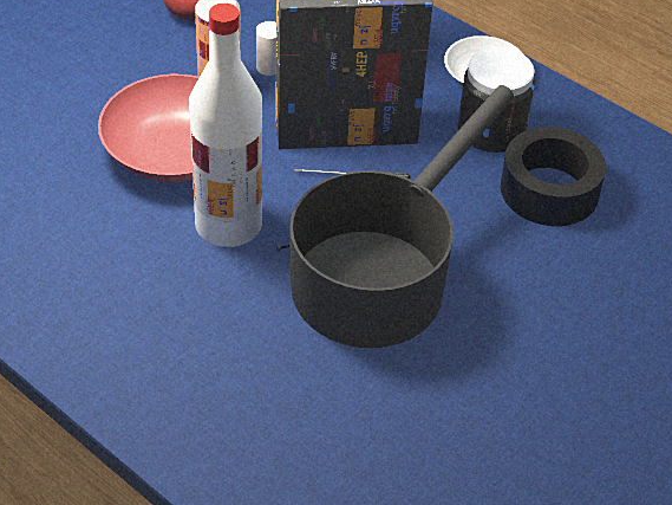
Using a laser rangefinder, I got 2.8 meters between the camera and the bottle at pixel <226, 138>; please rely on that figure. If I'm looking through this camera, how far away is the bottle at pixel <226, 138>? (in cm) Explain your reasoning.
Depth ≈ 280.0 cm (from the question)
There's nothing to calculate: the depth is 280.0 cm.
